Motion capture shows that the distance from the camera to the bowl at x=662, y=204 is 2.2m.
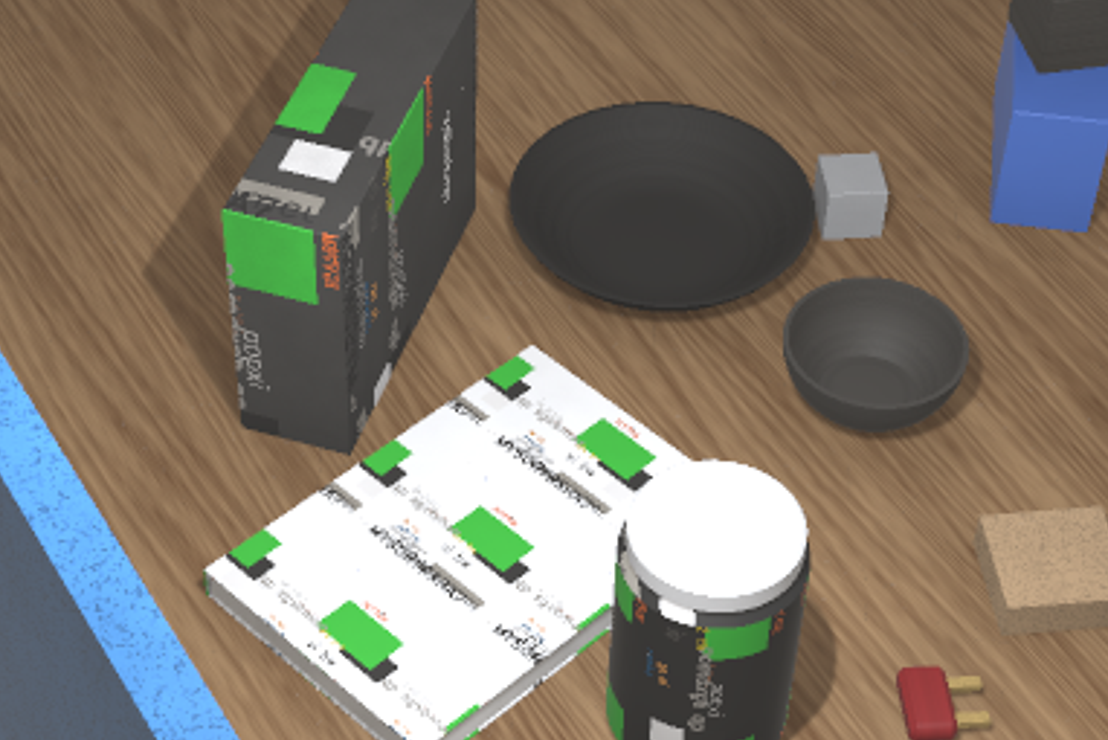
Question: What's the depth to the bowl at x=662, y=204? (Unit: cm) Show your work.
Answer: Depth = 220.0 cm (given)
Answer: 220.0 cm
